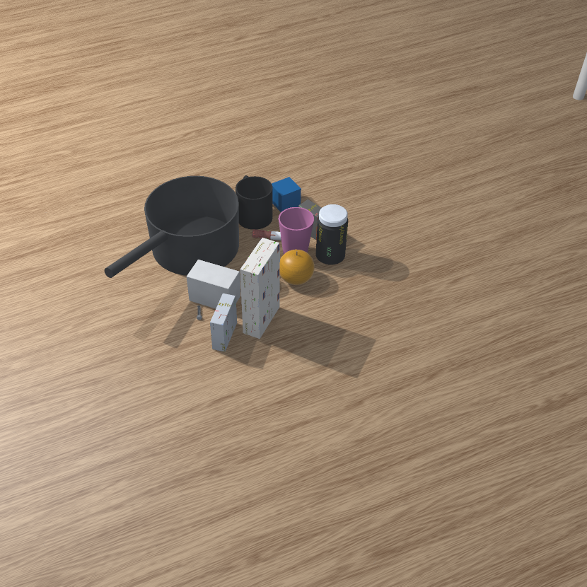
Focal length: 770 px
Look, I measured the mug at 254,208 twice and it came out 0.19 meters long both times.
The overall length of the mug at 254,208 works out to 0.19 meters.
